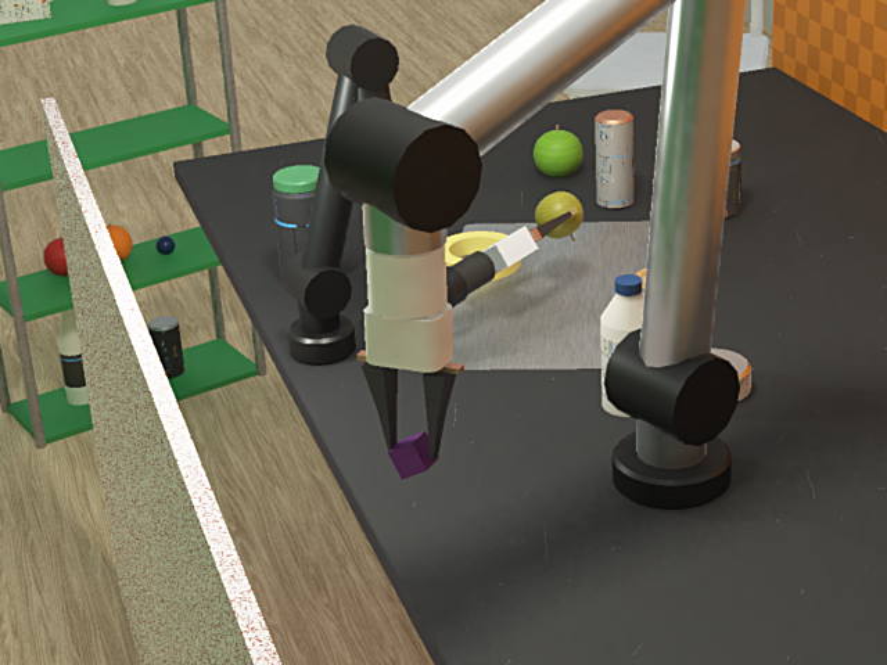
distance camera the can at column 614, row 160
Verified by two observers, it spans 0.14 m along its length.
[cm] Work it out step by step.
Real size = 14.0 cm (from the question)
Edges: (613, 110), (615, 209)
Apparent size = sqrt((615 - 613)^2 + (209 - 110)^2) = 99 px
Focal length: about 1800 px
Distance from the camera = focal length * real size / apparent size = 1800 * 14.0 / 99 = 254.5 cm
